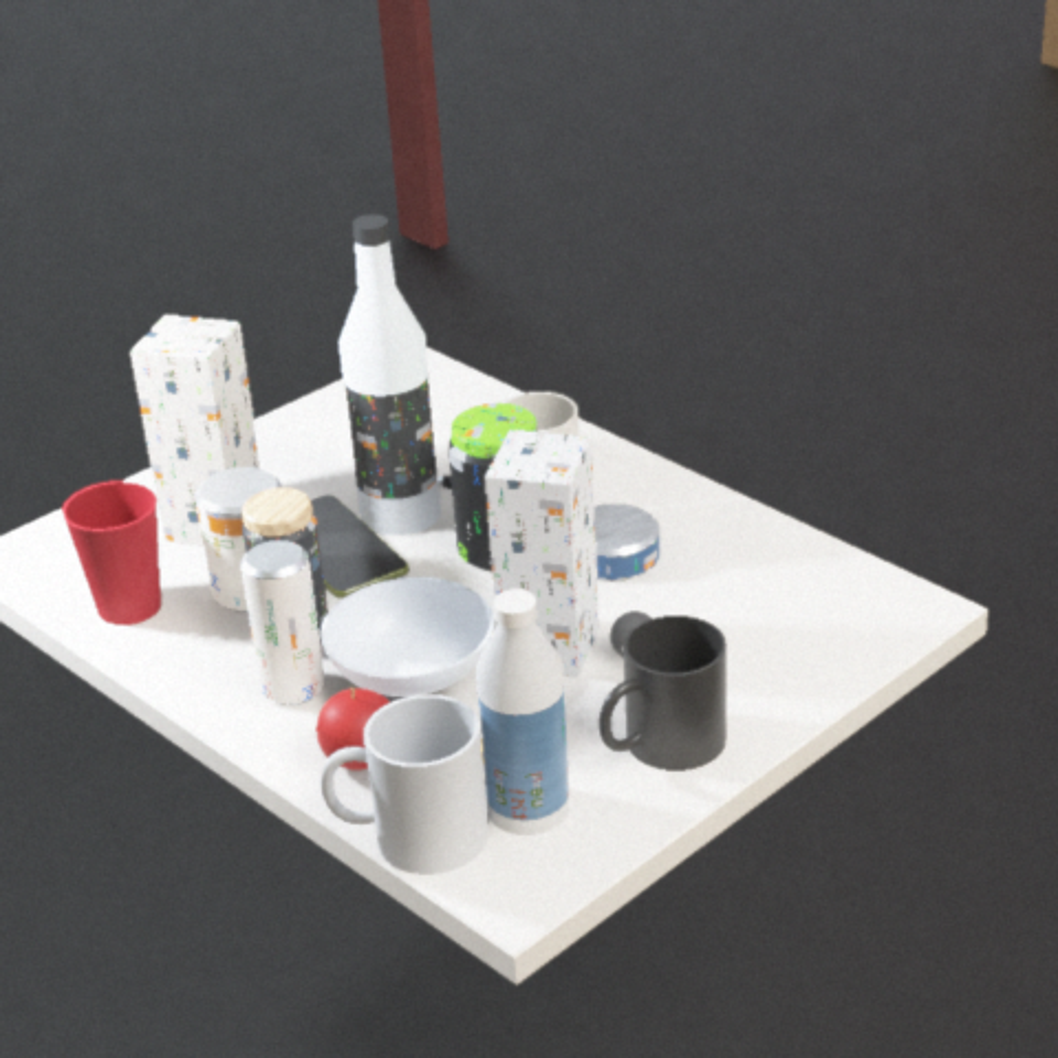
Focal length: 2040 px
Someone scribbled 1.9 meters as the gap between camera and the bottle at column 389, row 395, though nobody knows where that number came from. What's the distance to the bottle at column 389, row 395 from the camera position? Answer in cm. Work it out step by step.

Real size ≈ 7.2 cm
Edge pixels: (345, 379), (427, 371)
Apparent size = sqrt((427 - 345)^2 + (379 - 371)^2) = 82 px
Distance from the camera = focal length * real size / apparent size = 2040 * 7.2 / 82 = 179.1 cm
